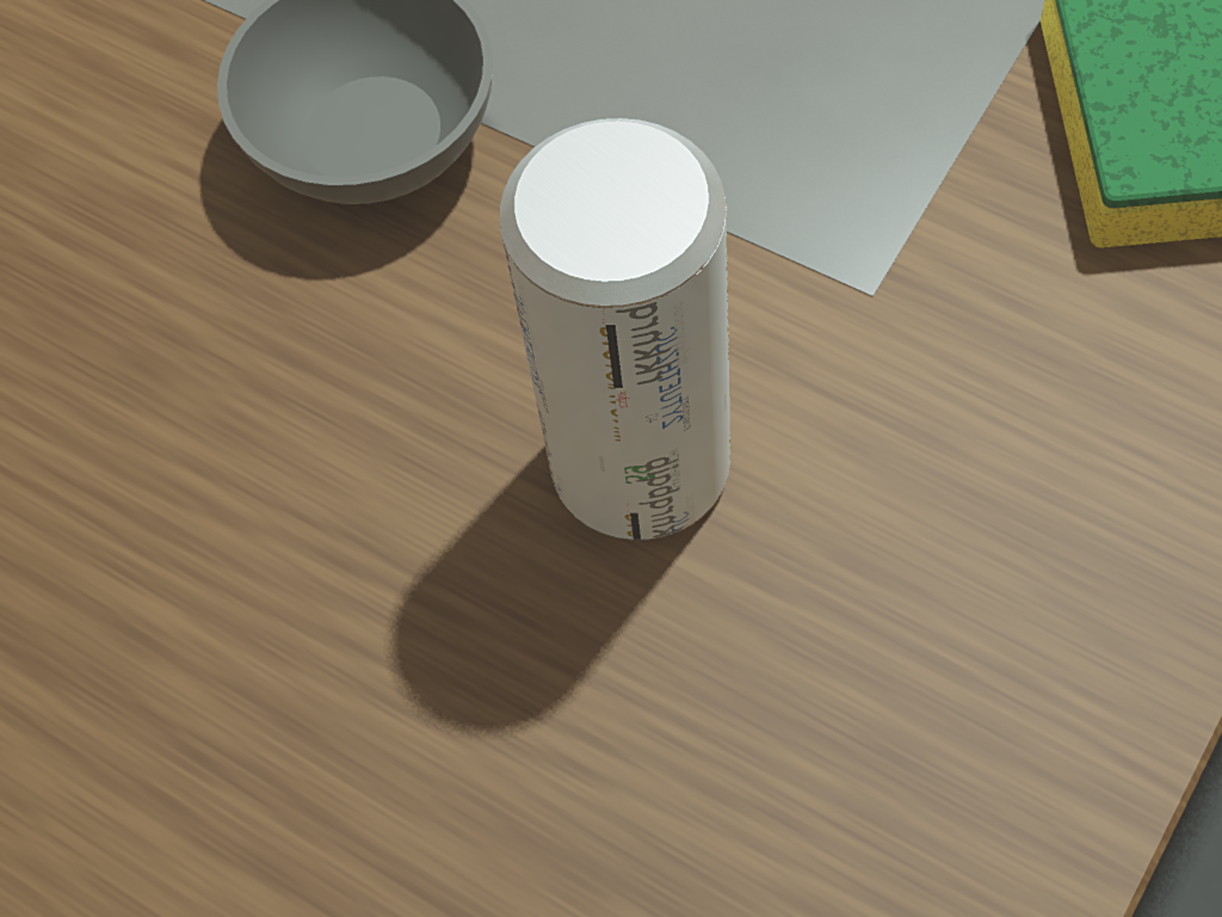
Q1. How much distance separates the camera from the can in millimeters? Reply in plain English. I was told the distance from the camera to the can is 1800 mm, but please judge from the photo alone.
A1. Around 420 millimetres.

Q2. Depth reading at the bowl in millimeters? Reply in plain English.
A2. Roughly 608 millimetres.

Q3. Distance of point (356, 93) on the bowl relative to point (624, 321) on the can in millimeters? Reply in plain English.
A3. I'd say 225 millimetres.

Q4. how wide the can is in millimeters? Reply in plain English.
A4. Around 51 millimetres across.

